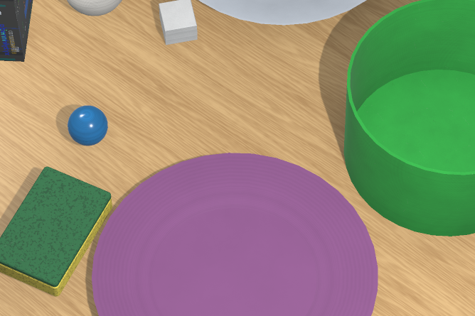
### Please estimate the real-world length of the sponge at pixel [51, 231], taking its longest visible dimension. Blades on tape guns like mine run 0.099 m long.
About 0.12 m

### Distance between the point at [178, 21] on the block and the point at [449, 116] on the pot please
About 0.29 m

